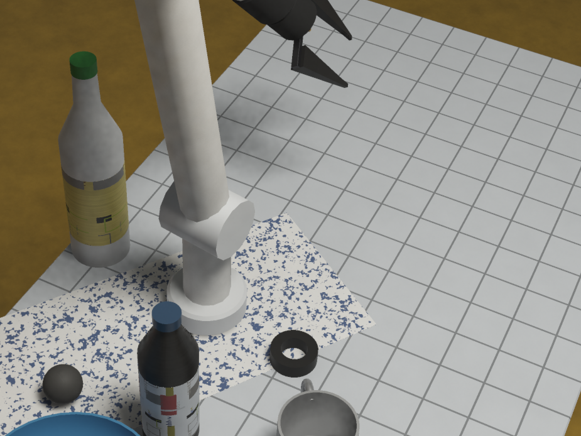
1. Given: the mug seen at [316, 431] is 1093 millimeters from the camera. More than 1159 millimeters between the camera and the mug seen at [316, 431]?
nope
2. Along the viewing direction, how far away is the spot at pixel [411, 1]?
2683 millimeters
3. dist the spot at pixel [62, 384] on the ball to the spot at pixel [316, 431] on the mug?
254 millimeters
